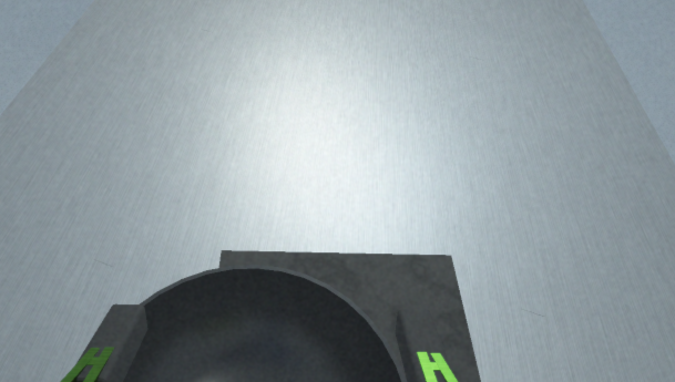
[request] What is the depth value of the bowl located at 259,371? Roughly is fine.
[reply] approximately 33 cm
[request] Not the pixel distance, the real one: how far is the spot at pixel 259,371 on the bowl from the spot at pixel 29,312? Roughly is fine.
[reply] approximately 19 cm
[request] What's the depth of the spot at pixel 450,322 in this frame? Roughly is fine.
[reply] approximately 38 cm
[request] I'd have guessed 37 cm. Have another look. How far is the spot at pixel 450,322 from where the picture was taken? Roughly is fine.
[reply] approximately 38 cm
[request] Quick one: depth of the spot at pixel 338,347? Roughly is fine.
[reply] approximately 32 cm
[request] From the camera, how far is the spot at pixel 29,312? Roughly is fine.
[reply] approximately 35 cm
